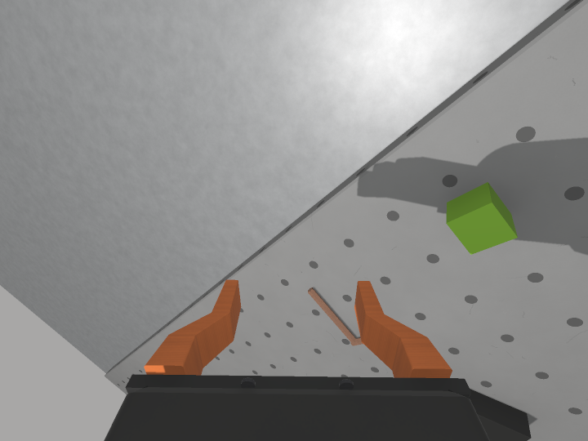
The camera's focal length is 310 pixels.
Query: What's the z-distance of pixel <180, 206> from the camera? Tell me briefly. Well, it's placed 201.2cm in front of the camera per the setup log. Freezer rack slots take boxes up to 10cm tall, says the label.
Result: Depth: 201.2cm.
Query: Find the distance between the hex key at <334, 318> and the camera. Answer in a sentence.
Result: The depth is 41.9cm.
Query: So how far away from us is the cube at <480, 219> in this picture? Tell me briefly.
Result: Depth: 24.5cm.
